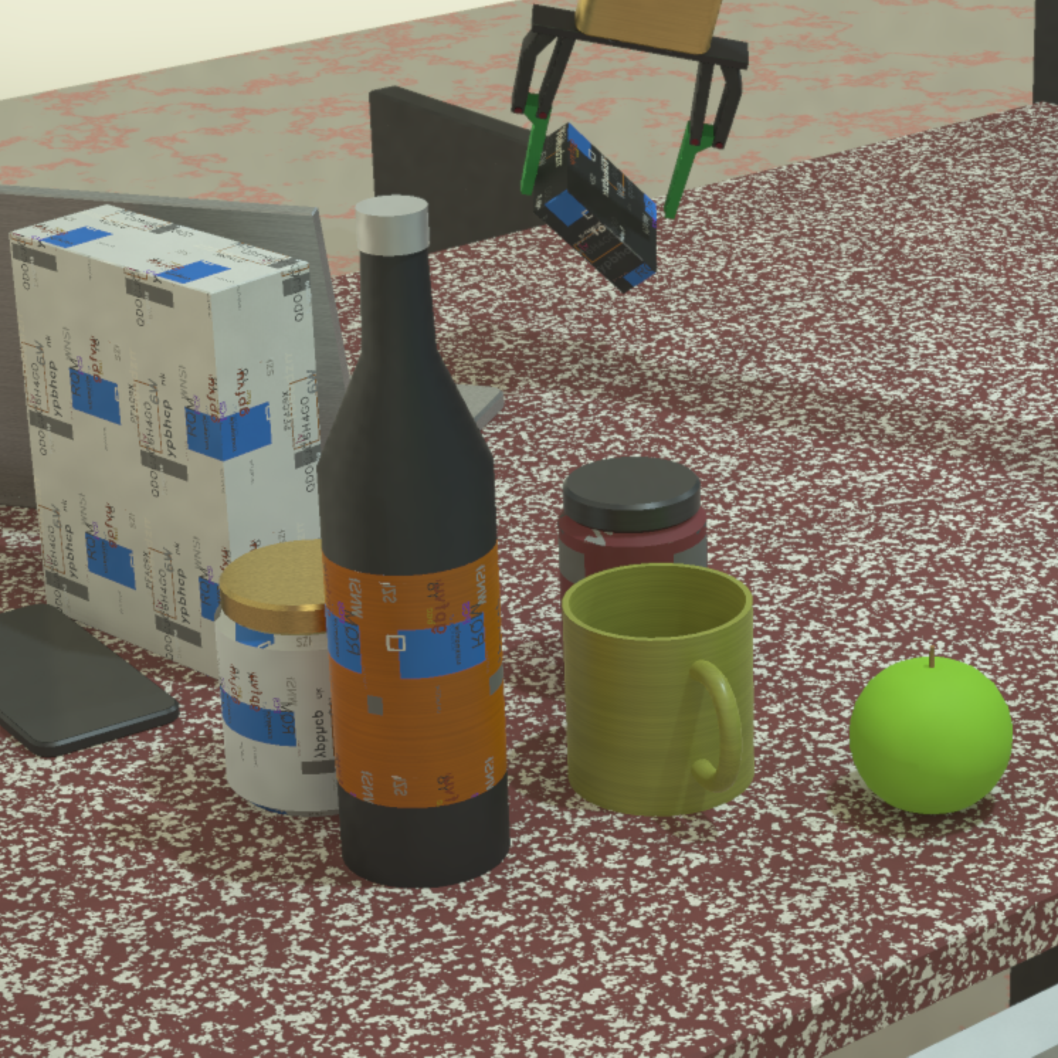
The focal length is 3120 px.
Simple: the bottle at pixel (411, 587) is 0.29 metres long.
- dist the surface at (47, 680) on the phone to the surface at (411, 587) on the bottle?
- approx. 0.3 metres
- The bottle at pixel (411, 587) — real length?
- 0.29 metres
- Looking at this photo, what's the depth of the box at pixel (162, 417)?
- approx. 1.45 metres
